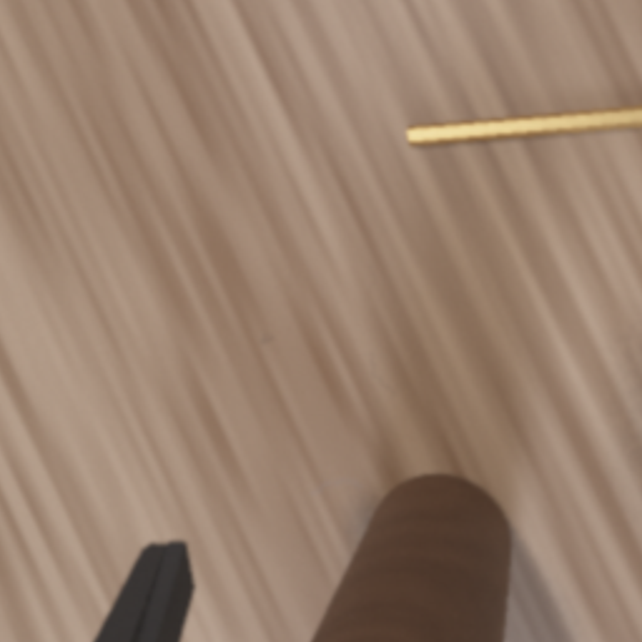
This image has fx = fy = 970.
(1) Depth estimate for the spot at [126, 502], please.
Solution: That's 19.6 cm.
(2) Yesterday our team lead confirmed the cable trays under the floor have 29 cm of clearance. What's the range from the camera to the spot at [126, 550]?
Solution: Maybe 19.8 cm.
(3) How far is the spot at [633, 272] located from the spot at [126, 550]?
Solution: ~11.1 cm
